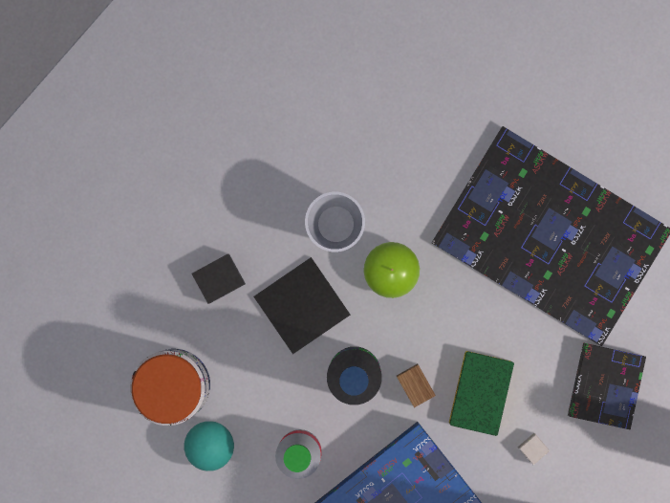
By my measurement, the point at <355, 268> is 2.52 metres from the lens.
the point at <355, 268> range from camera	2.52 metres
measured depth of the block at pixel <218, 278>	2.49 metres
